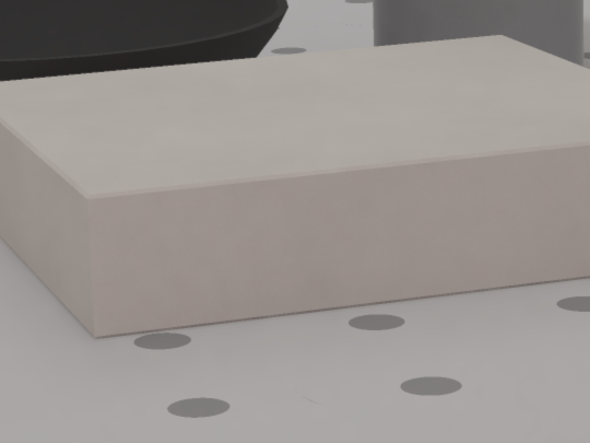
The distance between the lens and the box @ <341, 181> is 55.5 cm.
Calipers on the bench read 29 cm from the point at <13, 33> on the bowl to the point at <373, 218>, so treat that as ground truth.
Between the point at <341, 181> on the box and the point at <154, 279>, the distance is 4.6 cm.
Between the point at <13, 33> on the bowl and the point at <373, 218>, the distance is 29 cm.
